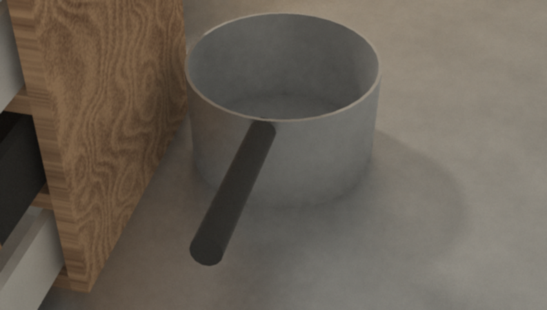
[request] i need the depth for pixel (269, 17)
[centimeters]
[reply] It's 80.3 cm away.
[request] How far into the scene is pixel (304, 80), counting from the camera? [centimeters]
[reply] It's 84.3 cm away.
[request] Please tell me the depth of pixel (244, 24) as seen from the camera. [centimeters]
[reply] 80 cm from the camera.
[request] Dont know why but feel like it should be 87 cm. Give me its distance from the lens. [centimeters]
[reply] Pixel (244, 24) sits about 80 cm away.
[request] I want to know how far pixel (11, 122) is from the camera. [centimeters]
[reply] Around 66.1 cm.
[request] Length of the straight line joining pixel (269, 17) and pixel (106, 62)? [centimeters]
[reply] approx 22.1 cm
